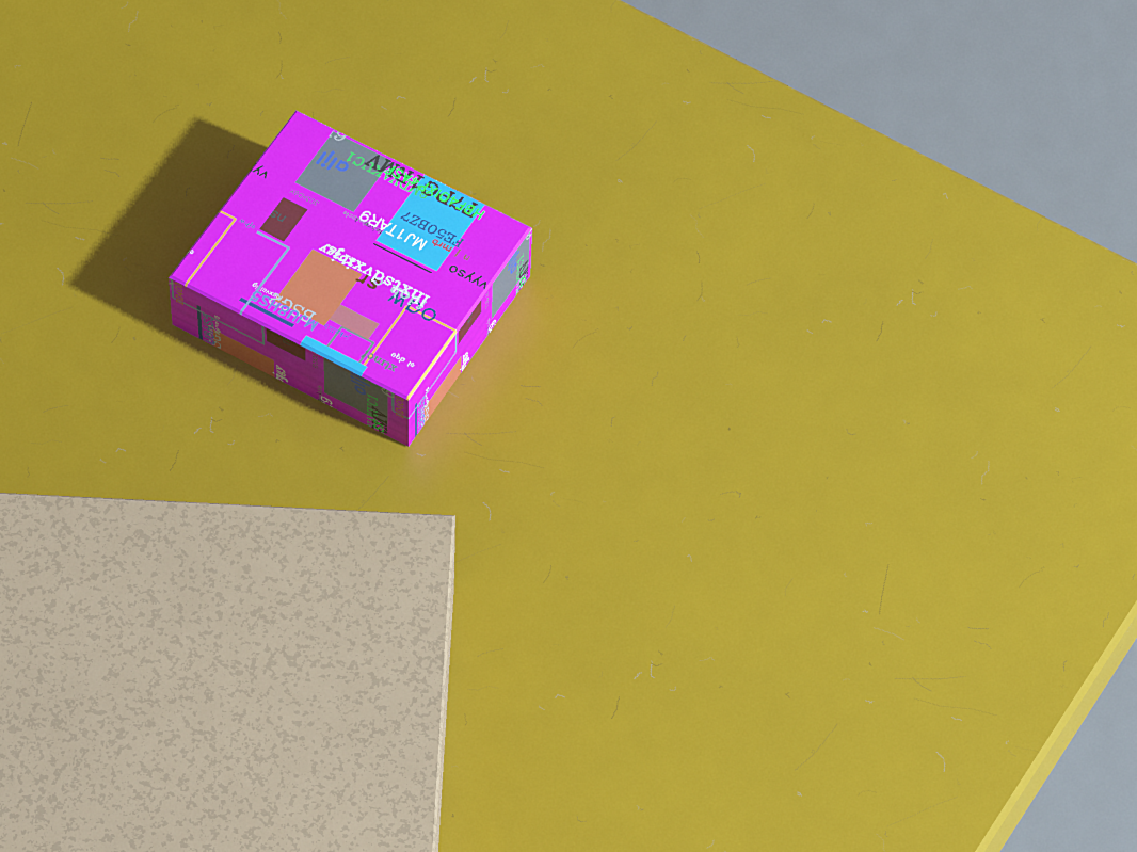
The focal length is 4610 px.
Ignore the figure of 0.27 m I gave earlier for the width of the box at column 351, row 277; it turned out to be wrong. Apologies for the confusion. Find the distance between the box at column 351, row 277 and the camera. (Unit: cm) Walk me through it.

Actual span ≈ 9.1 cm
Endpoints: (221, 208), (481, 343)
Span in pixels = √((481 - 221)² + (343 - 208)²) = 293 px
Depth = focal length · actual span / span in pixels = 4610 · 9.1 / 293 = 143.2 cm
